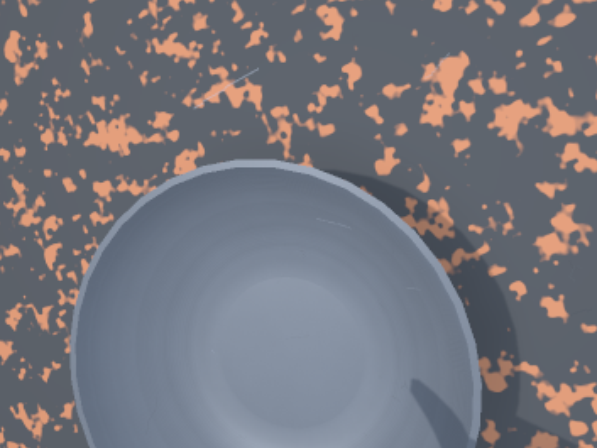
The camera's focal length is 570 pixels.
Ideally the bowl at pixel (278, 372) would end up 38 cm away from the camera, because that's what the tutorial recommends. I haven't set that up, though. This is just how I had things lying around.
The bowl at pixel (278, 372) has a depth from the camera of 27.7 cm.
